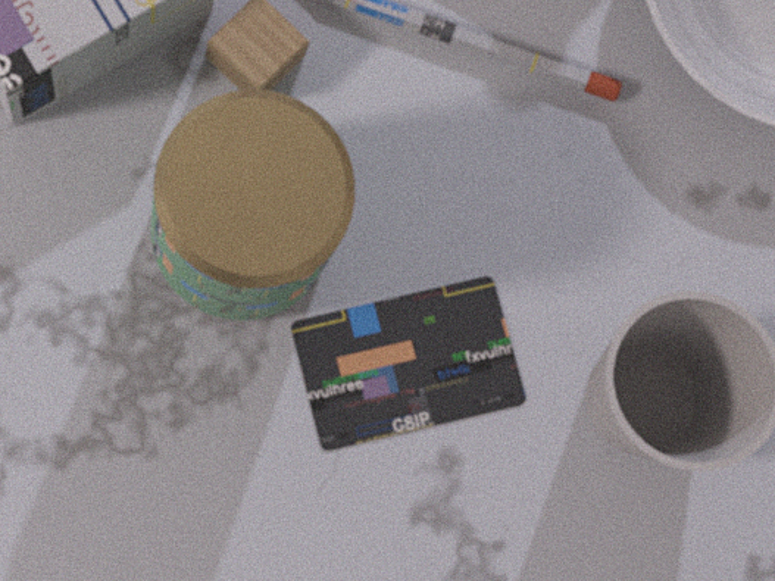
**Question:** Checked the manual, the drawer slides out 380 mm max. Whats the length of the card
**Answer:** 85 mm

